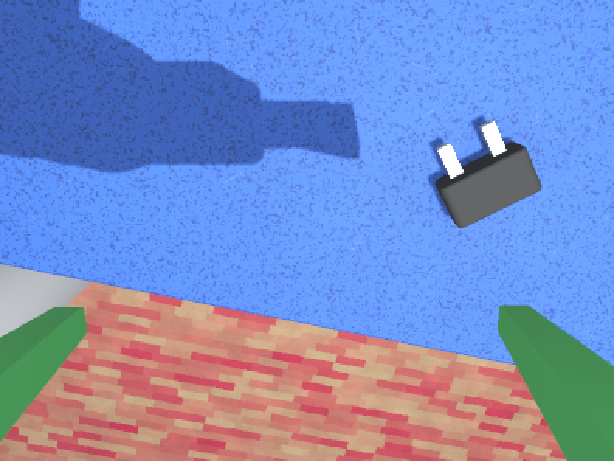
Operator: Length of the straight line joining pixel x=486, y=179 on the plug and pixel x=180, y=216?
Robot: 151 millimetres
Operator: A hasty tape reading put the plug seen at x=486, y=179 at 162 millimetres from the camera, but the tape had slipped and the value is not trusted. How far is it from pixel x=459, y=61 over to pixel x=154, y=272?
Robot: 187 millimetres
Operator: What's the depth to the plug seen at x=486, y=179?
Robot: 232 millimetres
